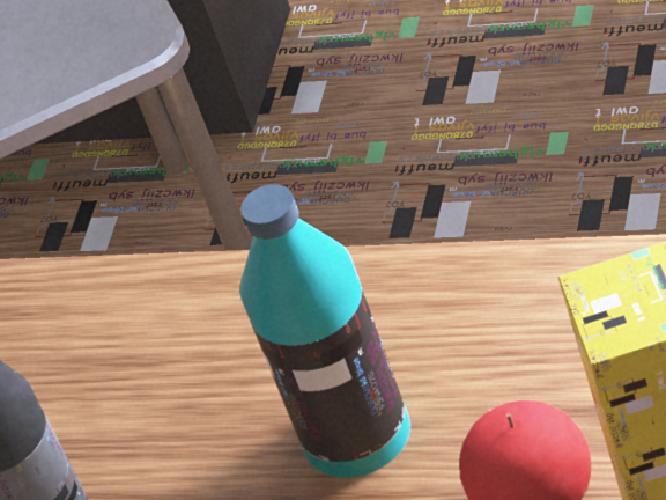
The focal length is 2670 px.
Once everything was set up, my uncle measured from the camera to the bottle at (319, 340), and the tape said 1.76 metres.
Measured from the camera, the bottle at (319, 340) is 1.76 metres away.
